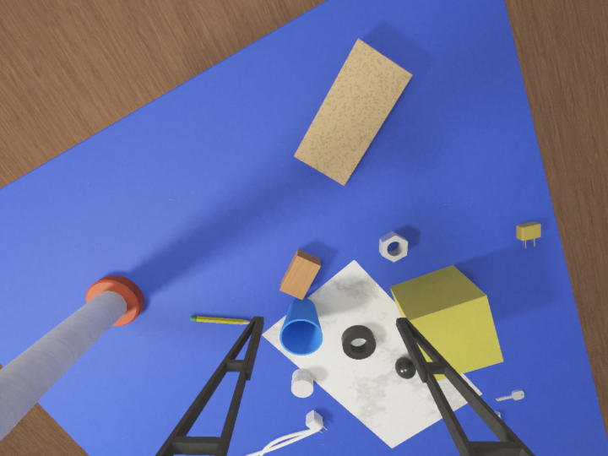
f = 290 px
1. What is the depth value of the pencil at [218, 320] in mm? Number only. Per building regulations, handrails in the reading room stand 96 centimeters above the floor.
503
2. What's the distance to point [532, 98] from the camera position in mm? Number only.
1211
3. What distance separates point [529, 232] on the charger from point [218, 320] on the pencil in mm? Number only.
521
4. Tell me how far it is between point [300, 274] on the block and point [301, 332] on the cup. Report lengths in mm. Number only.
104
